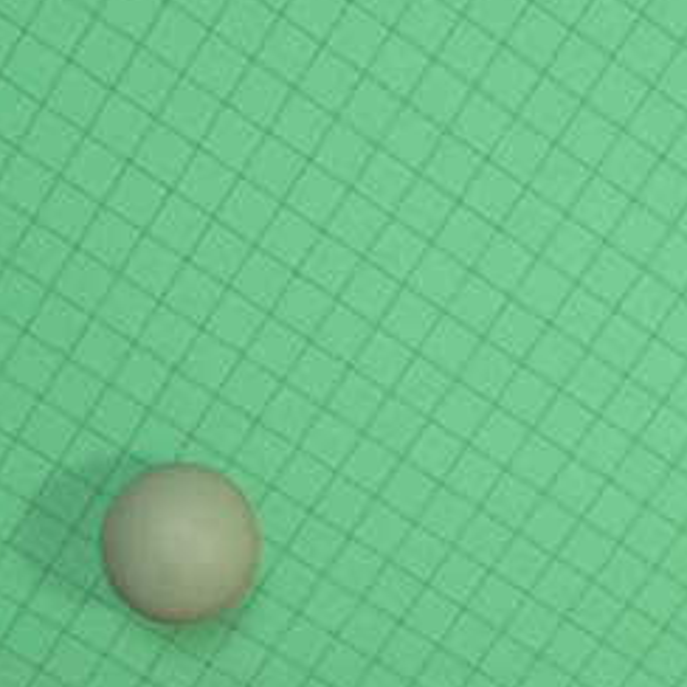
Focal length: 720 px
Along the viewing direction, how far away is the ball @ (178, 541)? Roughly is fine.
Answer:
0.26 metres
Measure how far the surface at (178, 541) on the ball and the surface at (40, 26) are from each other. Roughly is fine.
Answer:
0.22 metres
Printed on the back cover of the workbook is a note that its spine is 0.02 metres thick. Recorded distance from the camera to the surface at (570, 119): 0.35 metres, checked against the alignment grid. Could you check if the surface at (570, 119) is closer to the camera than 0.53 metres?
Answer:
yes
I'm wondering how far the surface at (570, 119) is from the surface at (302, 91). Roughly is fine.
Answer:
0.12 metres
